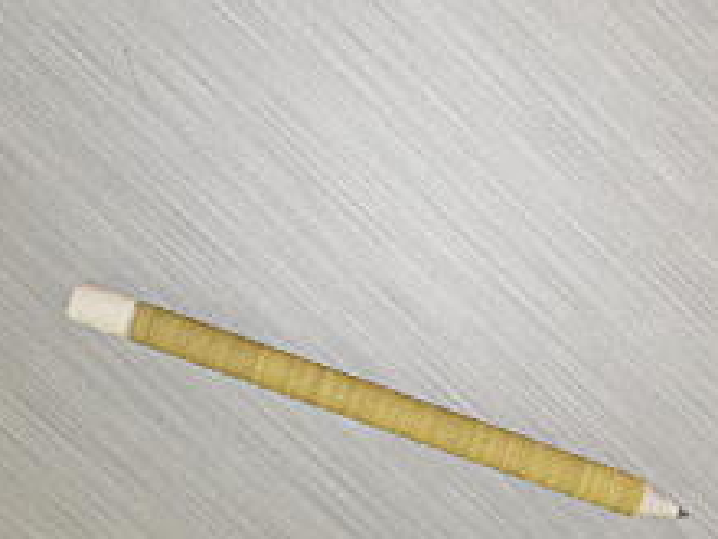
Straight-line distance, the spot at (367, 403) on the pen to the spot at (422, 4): 7.8 cm.
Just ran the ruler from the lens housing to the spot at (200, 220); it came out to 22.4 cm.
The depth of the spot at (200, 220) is 22.4 cm.
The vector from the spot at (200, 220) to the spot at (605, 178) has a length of 8.1 cm.
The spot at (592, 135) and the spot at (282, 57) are 6.3 cm apart.
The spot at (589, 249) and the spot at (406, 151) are 4.2 cm apart.
